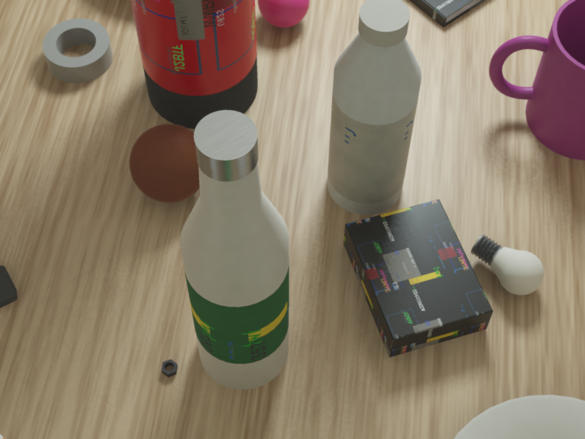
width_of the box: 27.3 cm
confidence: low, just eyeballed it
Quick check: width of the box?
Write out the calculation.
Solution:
Distance ≈ 65.8 cm
Opposite edges: (365, 297), (466, 256)
Size in the image = √((466 - 365)² + (297 - 256)²) = 109 px
Focal length ≈ 970 px
True size = distance × size in the image / focal length = 65.8 × 109 / 970 = 7.4 cm
